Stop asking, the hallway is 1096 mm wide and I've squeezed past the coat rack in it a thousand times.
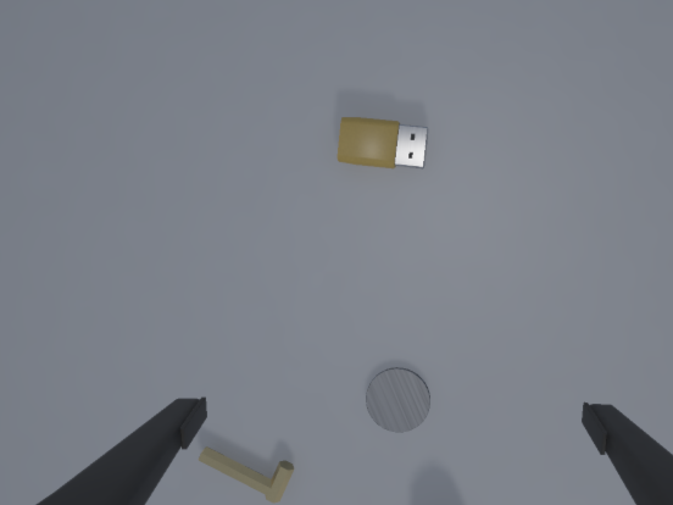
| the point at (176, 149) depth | 245 mm |
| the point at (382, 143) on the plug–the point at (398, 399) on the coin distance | 99 mm |
